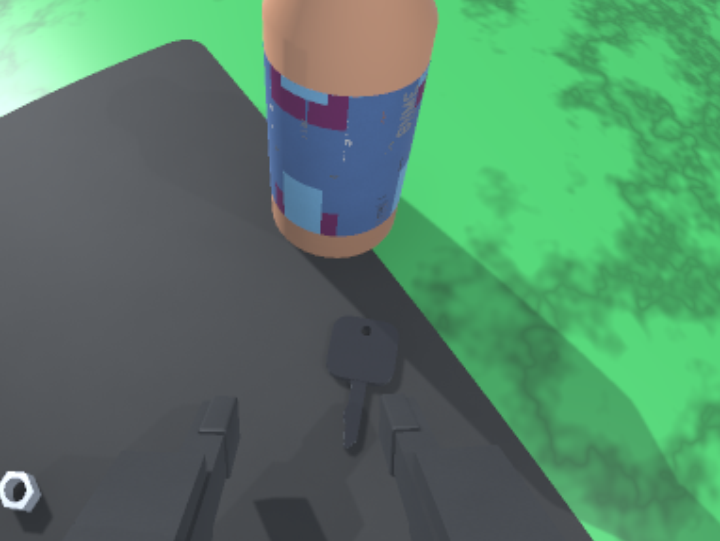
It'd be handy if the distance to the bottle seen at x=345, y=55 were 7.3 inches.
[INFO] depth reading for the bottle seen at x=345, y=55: 5.6 inches
